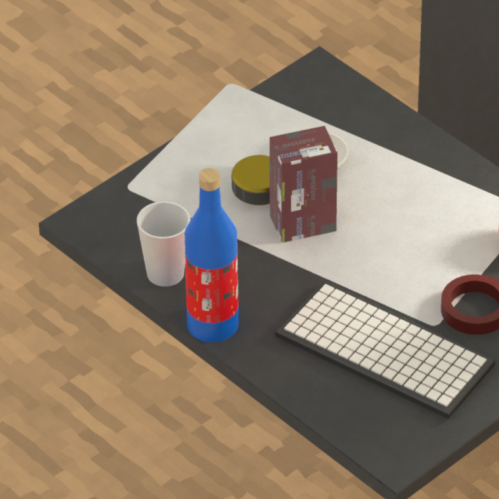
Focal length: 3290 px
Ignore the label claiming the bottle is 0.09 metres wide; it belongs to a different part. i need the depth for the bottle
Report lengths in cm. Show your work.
Real span ≈ 7.5 cm
Edge pixels: (185, 255), (237, 254)
Span in pixels = sqrt((237 - 185)^2 + (255 - 254)^2) = 52 px
Distance = focal length * real span / span in pixels = 3290 * 7.5 / 52 = 474.5 cm
